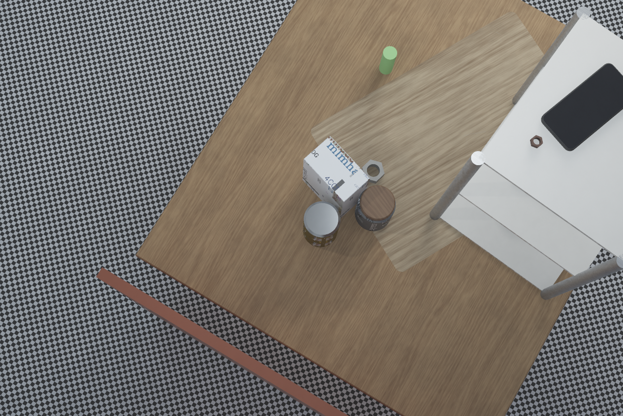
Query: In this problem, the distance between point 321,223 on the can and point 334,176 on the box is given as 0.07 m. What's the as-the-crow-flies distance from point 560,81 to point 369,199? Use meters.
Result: 0.33 m
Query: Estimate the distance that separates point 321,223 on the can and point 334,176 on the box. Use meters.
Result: 0.07 m
